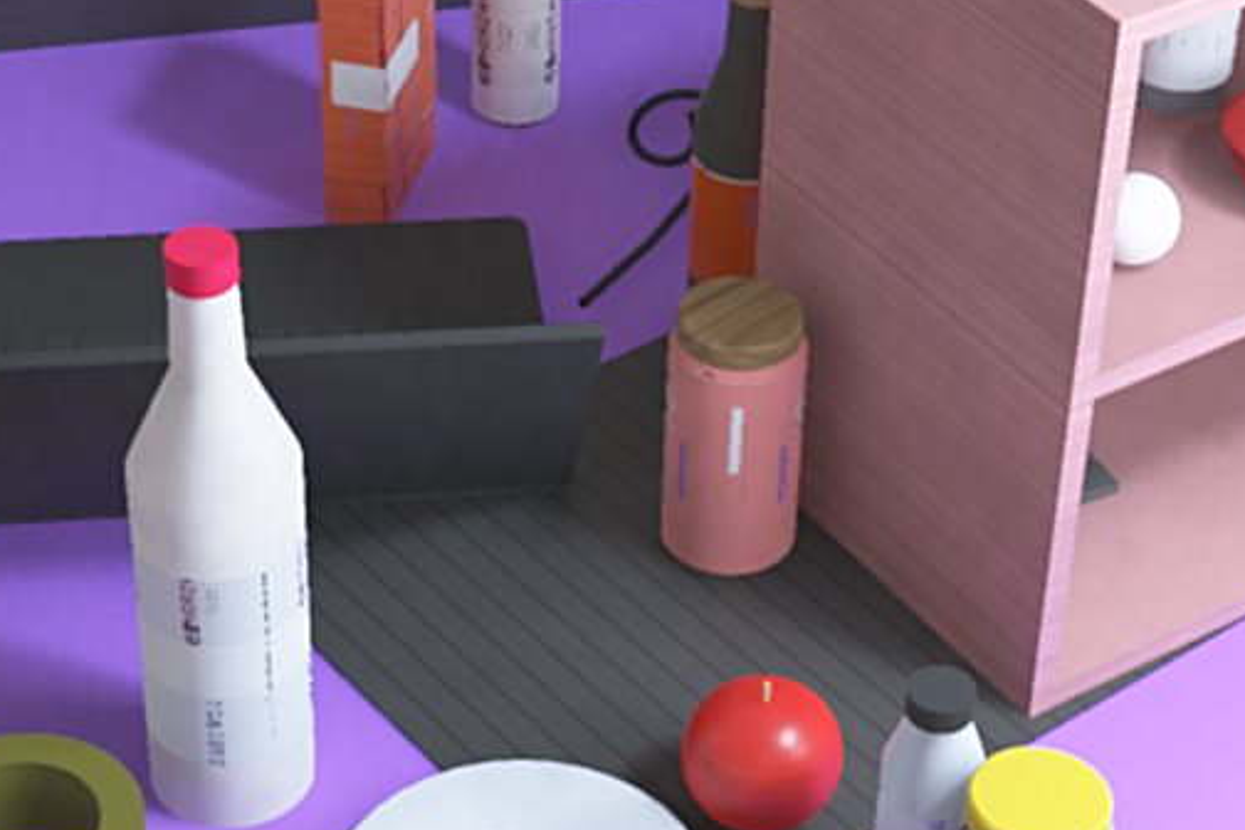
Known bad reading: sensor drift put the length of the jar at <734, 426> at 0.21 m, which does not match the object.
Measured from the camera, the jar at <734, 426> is 1.59 m away.
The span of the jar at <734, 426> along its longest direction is 0.15 m.
